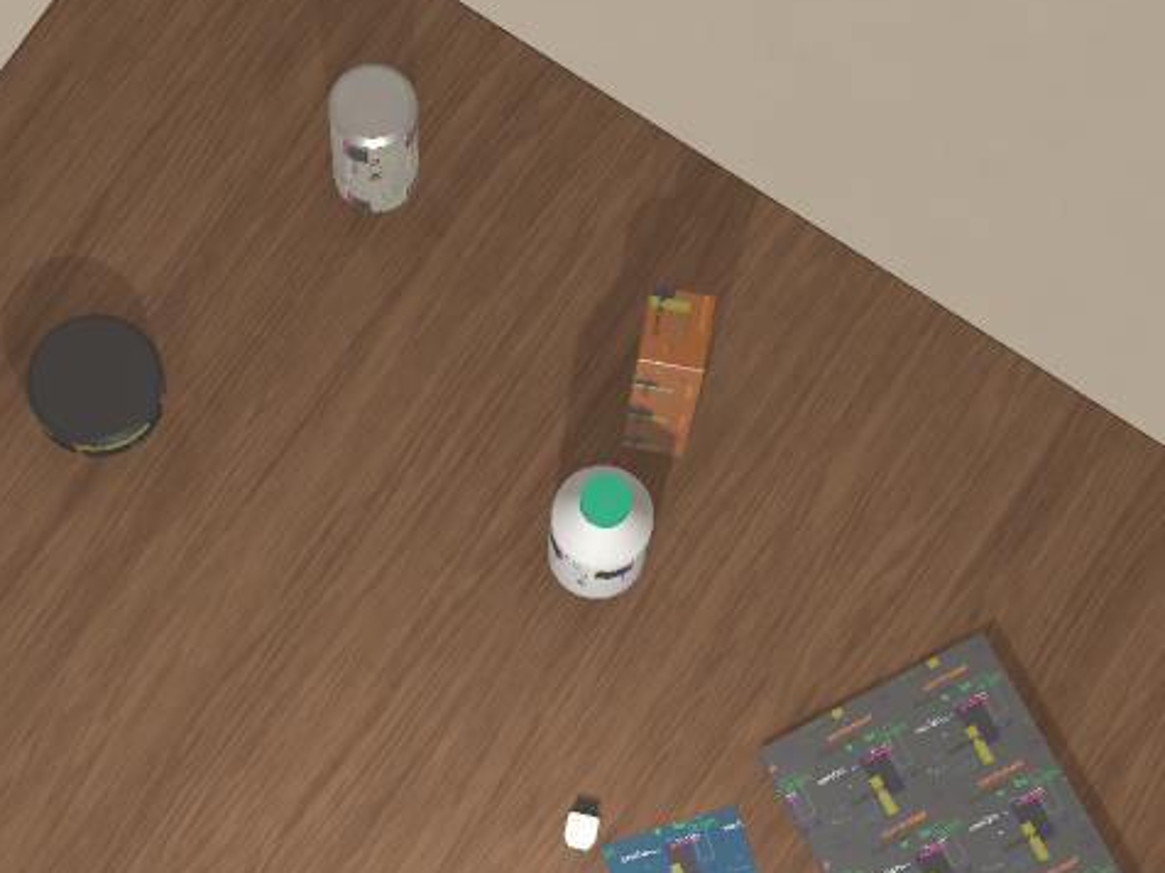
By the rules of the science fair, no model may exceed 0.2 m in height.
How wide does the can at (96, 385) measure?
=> Probably around 0.08 m.
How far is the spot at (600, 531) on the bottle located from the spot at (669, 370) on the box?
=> Close to 0.11 m.
